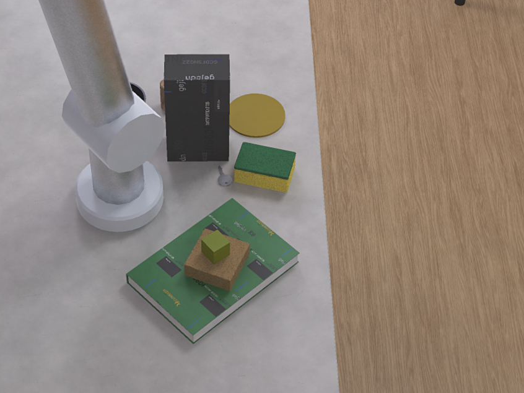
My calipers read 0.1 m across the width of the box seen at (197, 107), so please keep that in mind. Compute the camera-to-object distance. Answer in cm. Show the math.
Actual size ≈ 10.0 cm (from the question)
Endpoints: (165, 107), (229, 107)
Apparent size = 229 - 165 = 64 px
Focal length ≈ 1190 px
Distance = focal length · actual size / apparent size = 1190 · 10.0 / 64 = 185.9 cm
